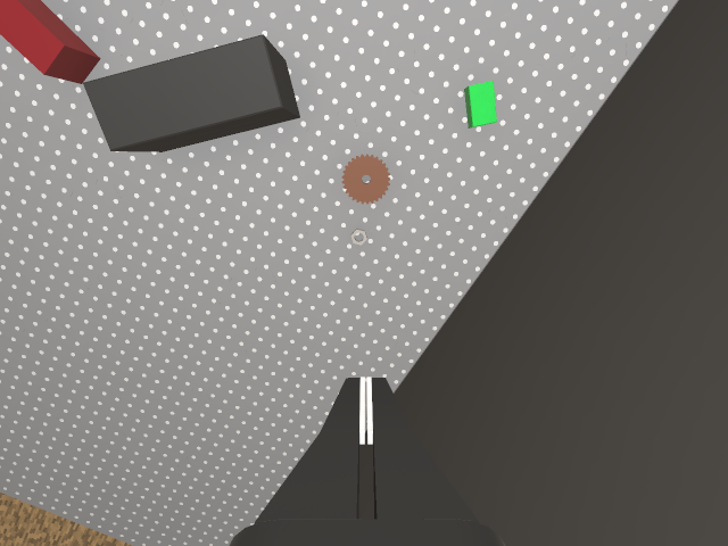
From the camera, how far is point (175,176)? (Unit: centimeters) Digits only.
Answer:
40.5
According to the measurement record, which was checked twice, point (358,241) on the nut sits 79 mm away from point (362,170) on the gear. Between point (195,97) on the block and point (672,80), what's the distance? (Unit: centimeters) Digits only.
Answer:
71.3
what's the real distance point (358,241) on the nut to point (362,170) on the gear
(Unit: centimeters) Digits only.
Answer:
7.9
